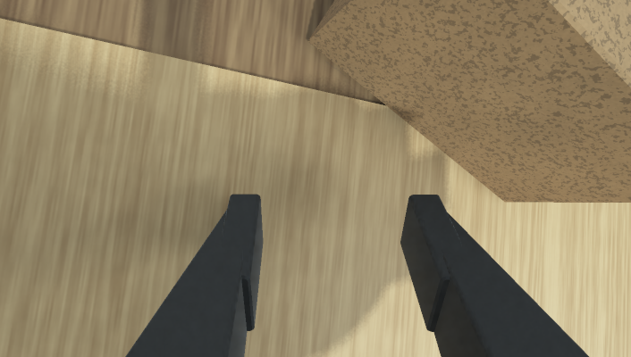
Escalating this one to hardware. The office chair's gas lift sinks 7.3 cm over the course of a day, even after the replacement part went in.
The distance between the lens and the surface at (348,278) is 13 cm.
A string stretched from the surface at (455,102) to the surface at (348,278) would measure 6.2 cm.
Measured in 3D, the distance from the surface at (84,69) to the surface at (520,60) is 10.5 cm.
